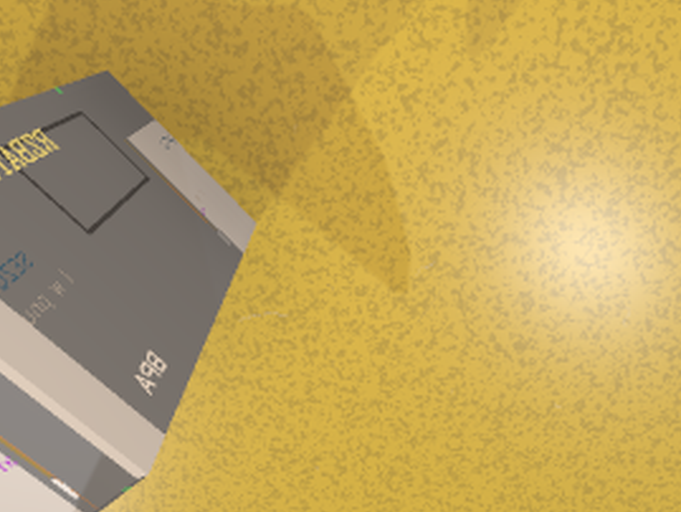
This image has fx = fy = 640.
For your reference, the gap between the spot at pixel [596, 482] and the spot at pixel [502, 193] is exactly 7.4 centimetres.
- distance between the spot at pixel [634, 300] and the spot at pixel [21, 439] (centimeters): 11.1
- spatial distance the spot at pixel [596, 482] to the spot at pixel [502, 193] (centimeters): 7.4
